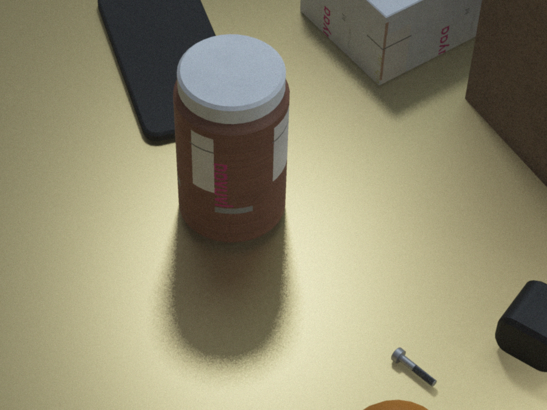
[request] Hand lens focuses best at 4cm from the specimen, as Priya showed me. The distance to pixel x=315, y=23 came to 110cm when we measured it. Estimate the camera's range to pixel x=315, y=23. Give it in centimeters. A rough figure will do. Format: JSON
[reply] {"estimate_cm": 110}
